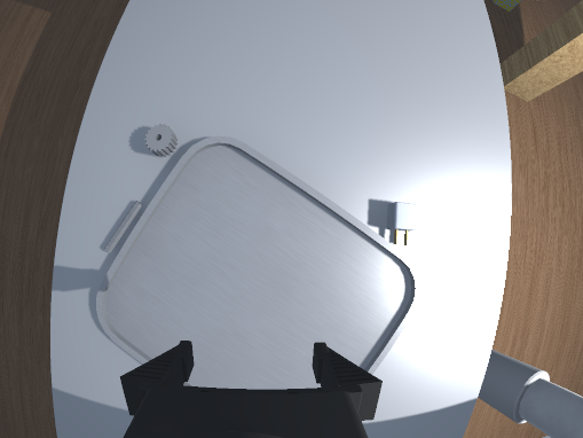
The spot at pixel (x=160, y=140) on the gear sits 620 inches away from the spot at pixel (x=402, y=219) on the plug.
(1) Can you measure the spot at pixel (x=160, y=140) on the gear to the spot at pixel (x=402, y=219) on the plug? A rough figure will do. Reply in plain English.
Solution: Roughly 10 inches. The 620 inches figure must have the wrong number or unit.
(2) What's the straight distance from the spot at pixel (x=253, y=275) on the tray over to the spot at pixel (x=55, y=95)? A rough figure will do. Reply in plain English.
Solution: roughly 47 inches
